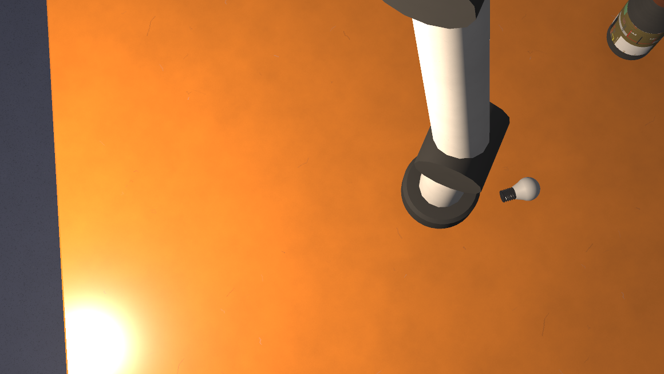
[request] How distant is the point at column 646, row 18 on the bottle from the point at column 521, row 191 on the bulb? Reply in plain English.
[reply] 21.7 cm or so.
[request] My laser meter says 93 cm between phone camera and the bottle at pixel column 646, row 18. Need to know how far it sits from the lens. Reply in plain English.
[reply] I'll go with the given 93 cm.
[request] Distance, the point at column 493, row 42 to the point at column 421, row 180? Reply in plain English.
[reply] It comes to 20.7 cm.
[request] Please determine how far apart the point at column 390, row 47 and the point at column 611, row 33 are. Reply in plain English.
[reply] It comes to 24.6 cm.
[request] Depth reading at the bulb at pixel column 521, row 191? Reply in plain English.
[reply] That's 96.8 cm.
